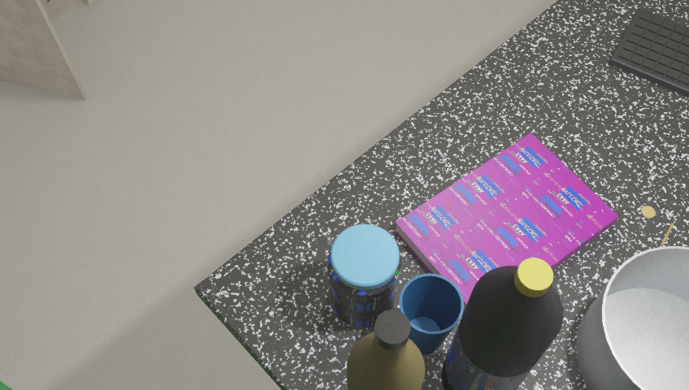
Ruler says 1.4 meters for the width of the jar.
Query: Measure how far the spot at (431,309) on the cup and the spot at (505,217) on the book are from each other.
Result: 0.172 meters
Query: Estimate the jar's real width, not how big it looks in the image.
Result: 1.4 meters can't be right. It looks like about 0.081 meters.
